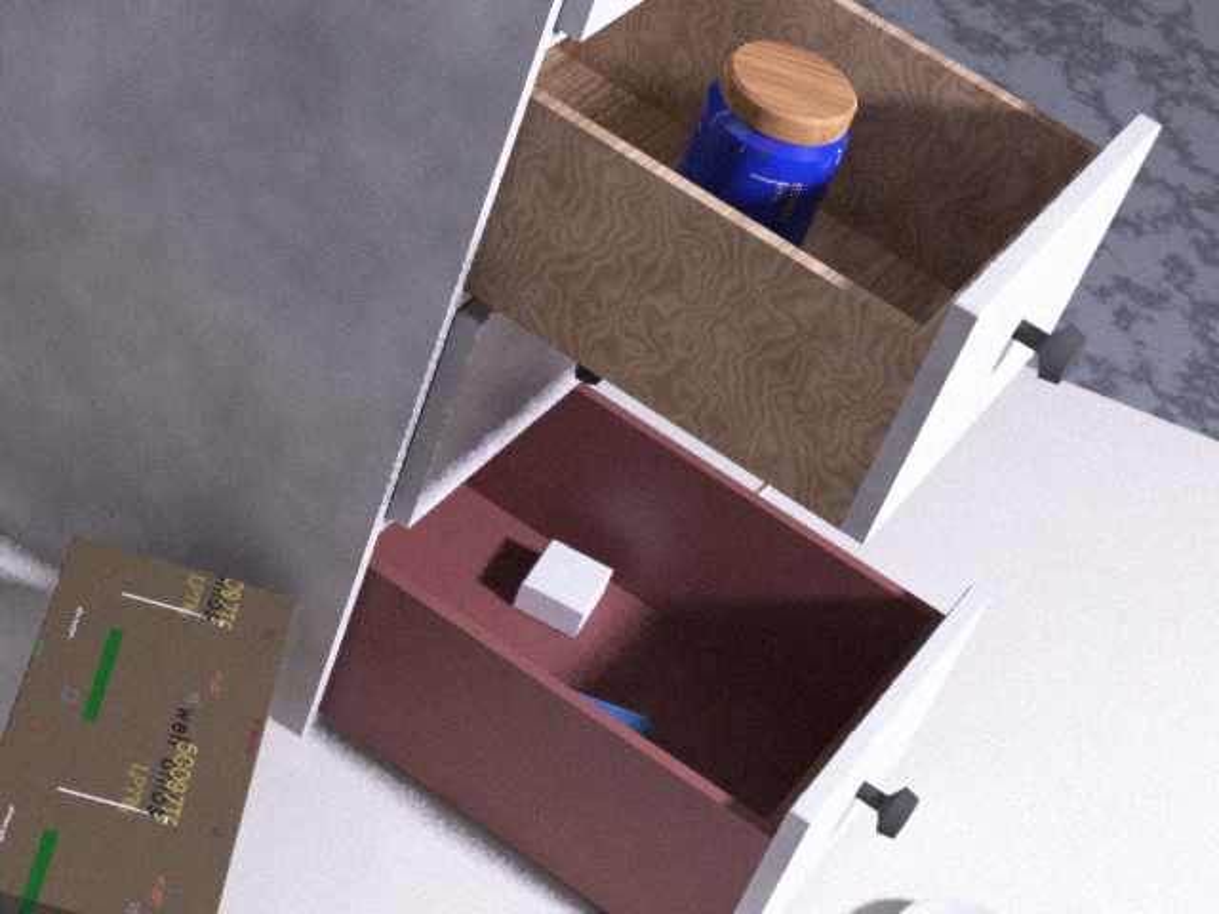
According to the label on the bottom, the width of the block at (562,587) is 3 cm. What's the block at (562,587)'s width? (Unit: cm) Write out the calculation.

Physical span = 3.0 cm (given)
No estimate is needed, so the answer is 3.0 cm.
